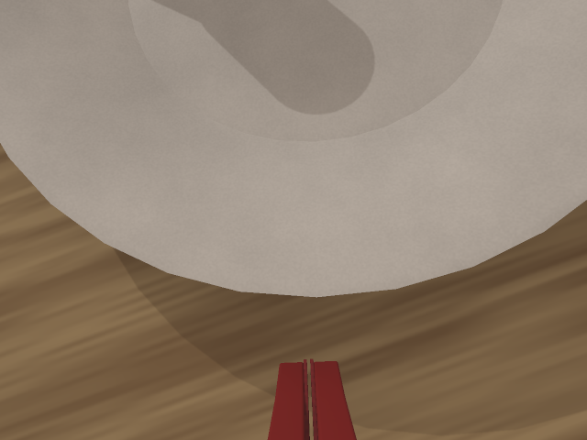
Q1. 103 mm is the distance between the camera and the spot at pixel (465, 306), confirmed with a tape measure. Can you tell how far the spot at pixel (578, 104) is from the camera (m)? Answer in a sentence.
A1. The depth is 0.097 meters.

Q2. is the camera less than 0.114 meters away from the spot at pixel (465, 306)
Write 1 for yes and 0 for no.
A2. 1

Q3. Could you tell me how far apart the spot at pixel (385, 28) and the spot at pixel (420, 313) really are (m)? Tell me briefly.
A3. Straight line: 0.076 meters.

